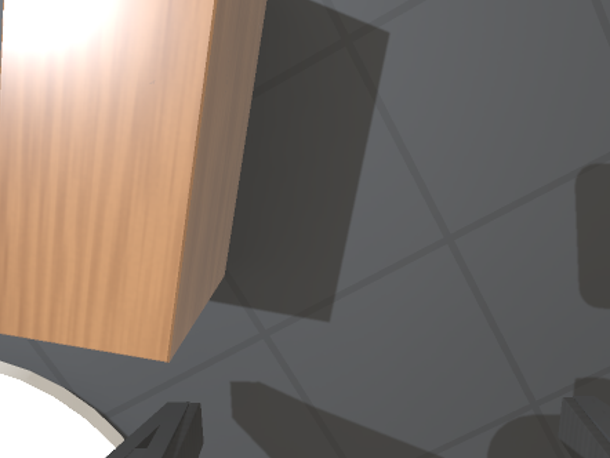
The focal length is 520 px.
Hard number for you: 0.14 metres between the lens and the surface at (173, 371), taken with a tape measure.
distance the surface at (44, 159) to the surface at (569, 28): 0.11 metres
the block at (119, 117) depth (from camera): 0.08 metres
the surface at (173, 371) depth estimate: 0.14 metres
